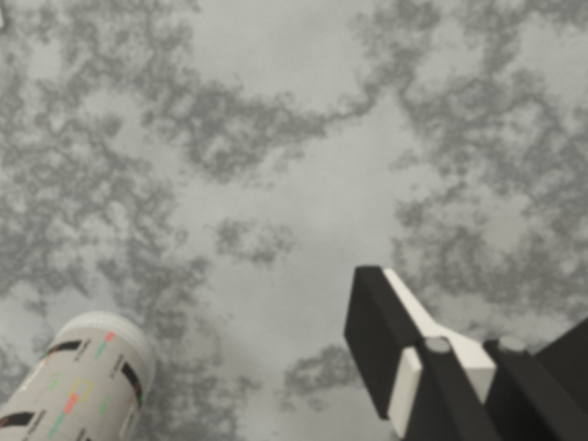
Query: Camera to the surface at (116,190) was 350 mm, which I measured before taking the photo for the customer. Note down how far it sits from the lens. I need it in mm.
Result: 350
